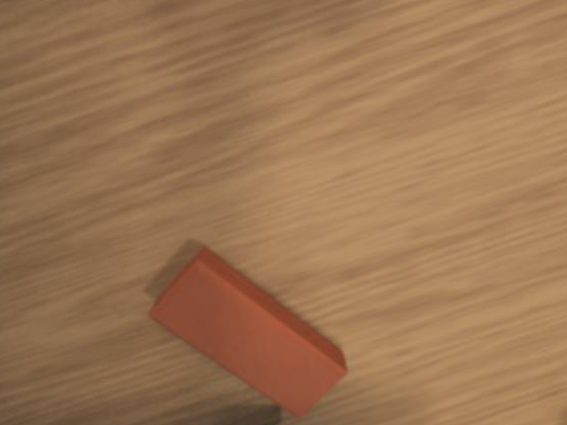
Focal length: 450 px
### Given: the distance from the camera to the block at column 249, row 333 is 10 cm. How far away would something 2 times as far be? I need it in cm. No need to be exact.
20 cm

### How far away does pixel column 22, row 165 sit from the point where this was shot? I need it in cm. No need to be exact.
10 cm

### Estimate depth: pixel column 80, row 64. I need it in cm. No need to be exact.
9 cm

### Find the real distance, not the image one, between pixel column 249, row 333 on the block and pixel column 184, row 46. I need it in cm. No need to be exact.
6 cm

